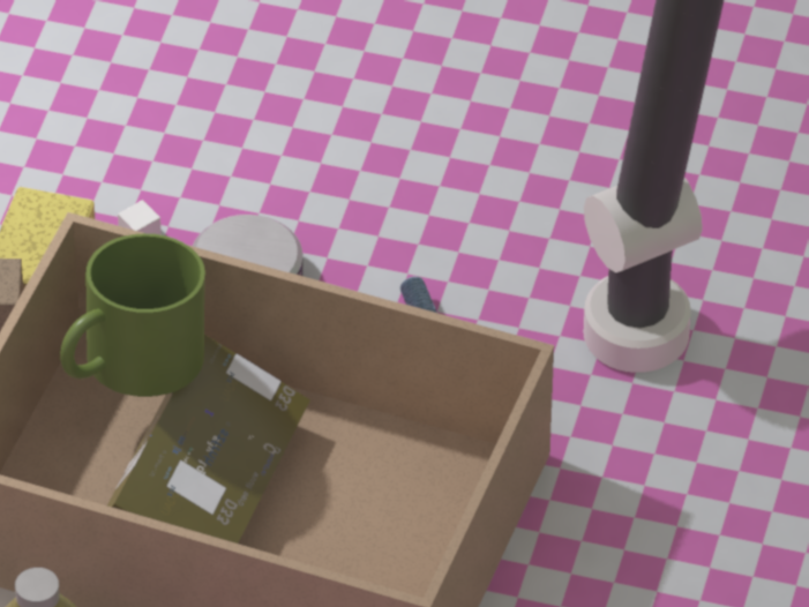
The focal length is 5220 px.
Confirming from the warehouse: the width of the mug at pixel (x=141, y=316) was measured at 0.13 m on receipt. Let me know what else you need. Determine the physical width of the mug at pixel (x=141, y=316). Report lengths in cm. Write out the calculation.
Real span = 13.0 cm (given)
So the width is 13.0 cm.
